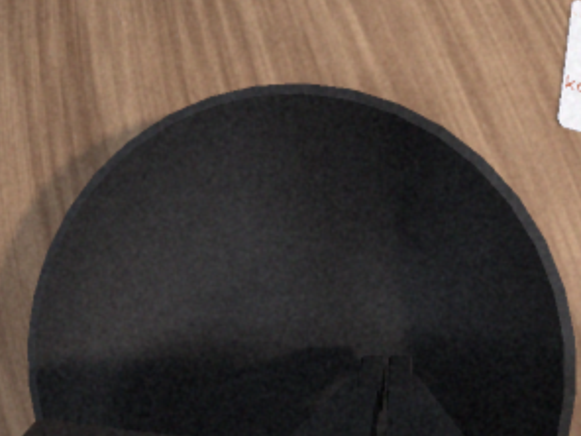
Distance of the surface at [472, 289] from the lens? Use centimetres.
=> roughly 13.9 centimetres
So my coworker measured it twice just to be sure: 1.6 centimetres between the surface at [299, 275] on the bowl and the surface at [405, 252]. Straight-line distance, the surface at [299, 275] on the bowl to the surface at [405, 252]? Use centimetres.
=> 1.6 centimetres
